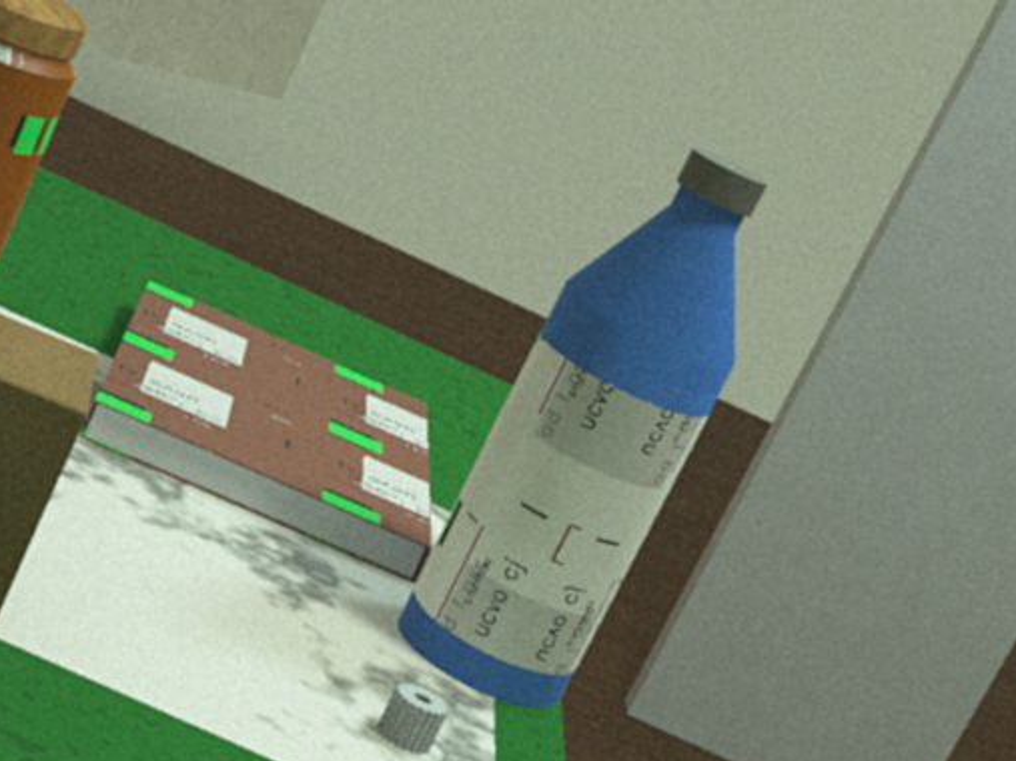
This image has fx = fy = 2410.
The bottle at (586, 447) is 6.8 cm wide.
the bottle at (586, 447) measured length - 21.6 cm
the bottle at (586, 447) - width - 6.8 cm
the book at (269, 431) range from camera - 102.7 cm
